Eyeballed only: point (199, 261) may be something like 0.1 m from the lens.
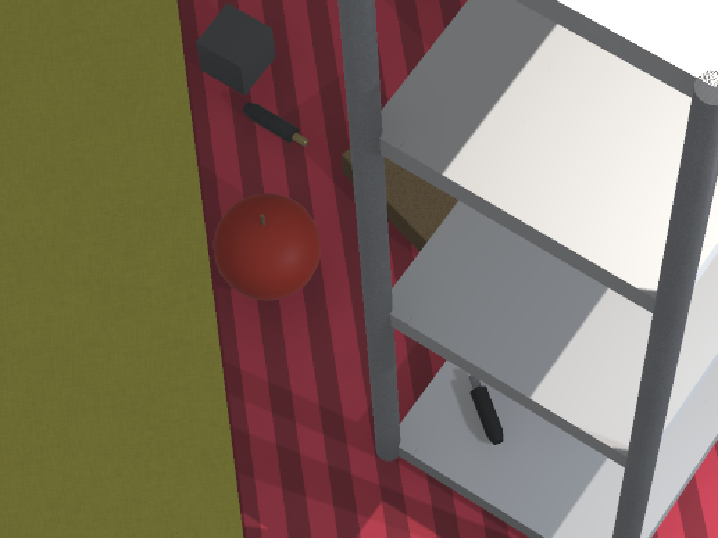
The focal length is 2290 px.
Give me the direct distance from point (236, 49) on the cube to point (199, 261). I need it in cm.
84.2
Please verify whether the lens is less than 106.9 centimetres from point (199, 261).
No
